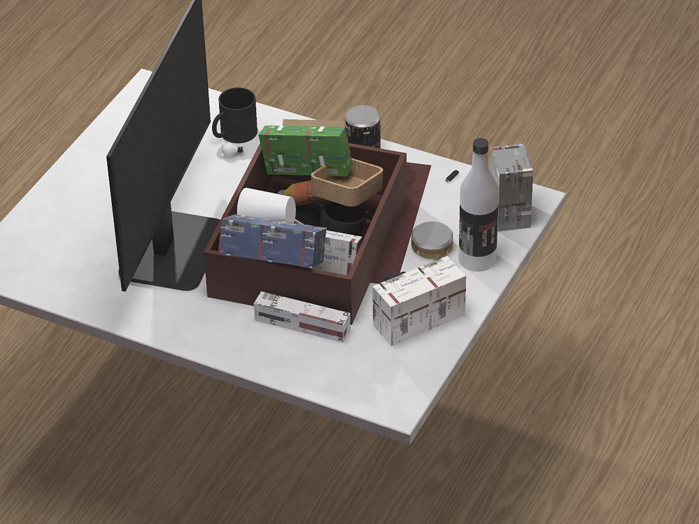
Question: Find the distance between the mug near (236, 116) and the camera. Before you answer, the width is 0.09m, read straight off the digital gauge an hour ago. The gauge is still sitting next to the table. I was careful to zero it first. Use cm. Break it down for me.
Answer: Physical size = 9.0 cm (as stated)
Opposite edges: (216, 115), (256, 115)
Apparent size = 256 − 216 = 40 px
Focal length ≈ 2250 px
Distance = focal length × physical size ÷ apparent size = 2250 × 9.0 ÷ 40 = 506.2 cm
